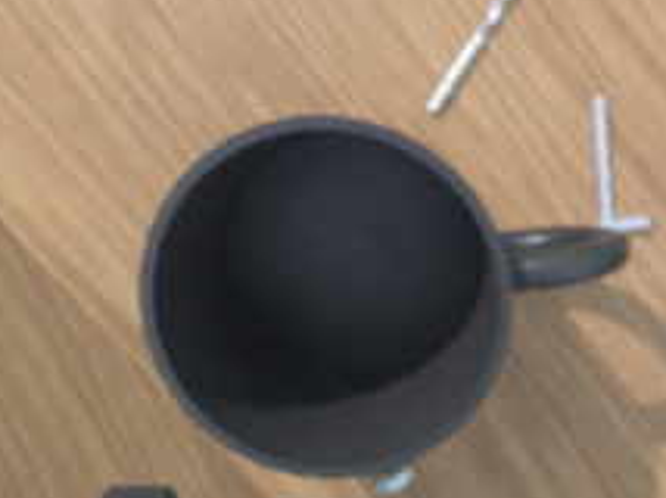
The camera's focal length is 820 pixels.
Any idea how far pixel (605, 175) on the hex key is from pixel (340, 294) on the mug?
93 mm
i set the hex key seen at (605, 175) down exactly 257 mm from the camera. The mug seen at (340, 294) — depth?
271 mm
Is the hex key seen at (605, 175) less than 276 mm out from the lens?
yes
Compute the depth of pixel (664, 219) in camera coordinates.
261 mm
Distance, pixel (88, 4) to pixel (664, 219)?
188 mm
